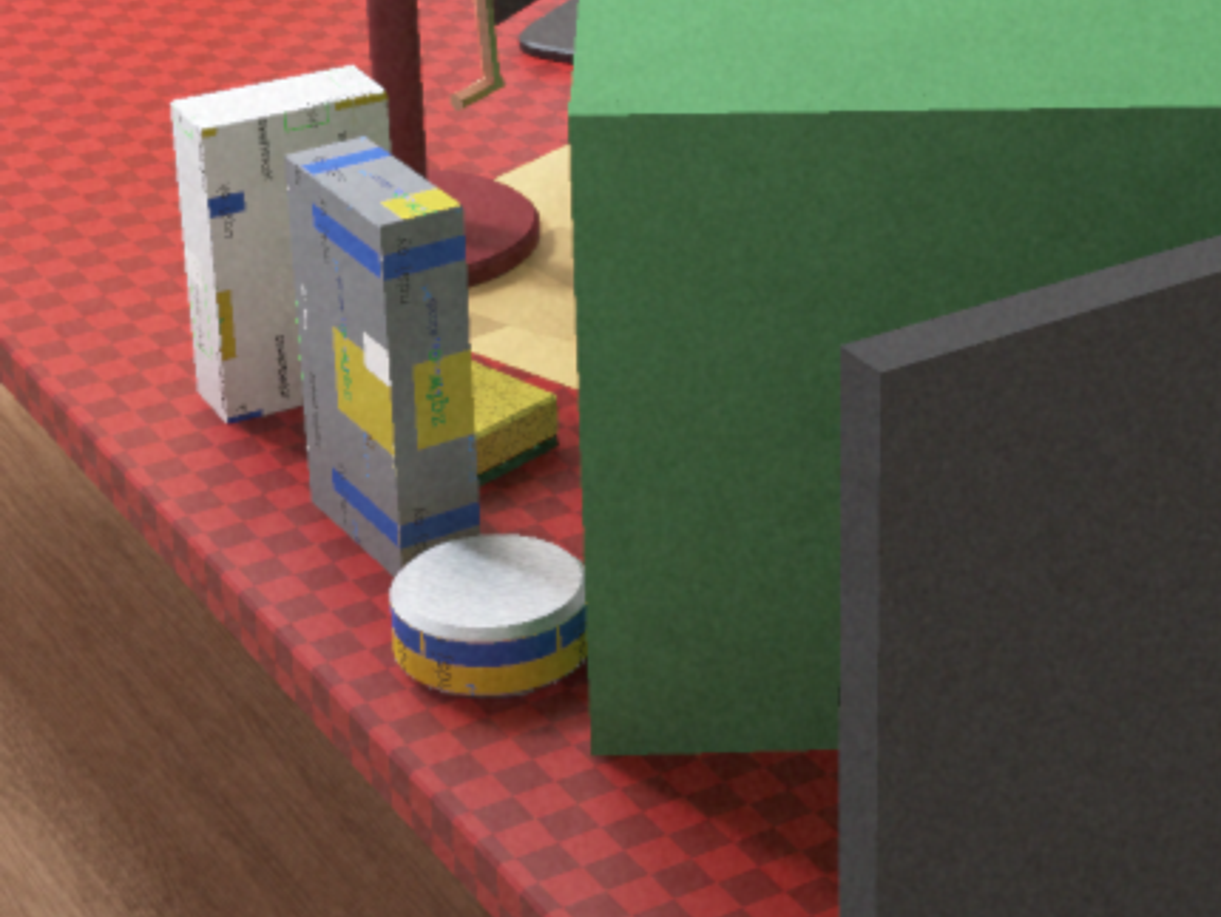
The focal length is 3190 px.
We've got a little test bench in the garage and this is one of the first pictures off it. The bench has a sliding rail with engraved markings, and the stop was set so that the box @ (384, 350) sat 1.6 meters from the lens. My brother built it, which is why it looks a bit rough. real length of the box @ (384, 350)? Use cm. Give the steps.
Distance = 160.0 cm (your figure)
Endpoints: (370, 142), (403, 567)
Apparent span = sqrt((403 - 370)^2 + (567 - 142)^2) = 426 px
Real span = distance * apparent span / focal length = 160.0 * 426 / 3190 = 21.4 cm
